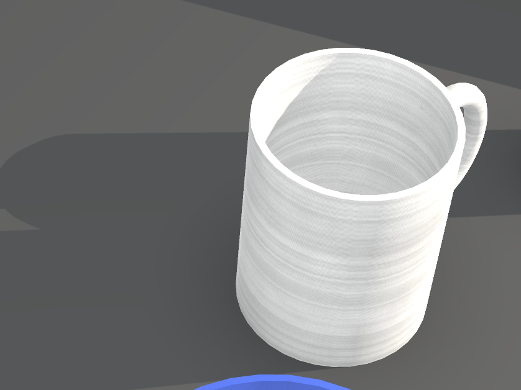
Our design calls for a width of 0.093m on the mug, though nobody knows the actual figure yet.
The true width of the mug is 0.082m.
